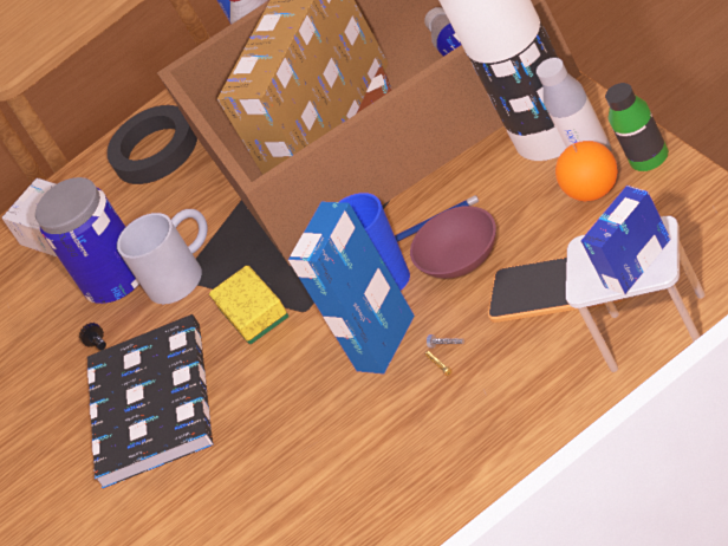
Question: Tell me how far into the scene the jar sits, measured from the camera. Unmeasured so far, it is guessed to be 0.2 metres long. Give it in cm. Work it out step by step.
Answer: Physical size ≈ 15.4 cm
Edges: (54, 186), (127, 295)
Size in pixels = sqrt((127 - 54)^2 + (295 - 186)^2) = 131 px
Focal length ≈ 2720 px
Depth = focal length * physical size / size in pixels = 2720 * 15.4 / 131 = 319.8 cm
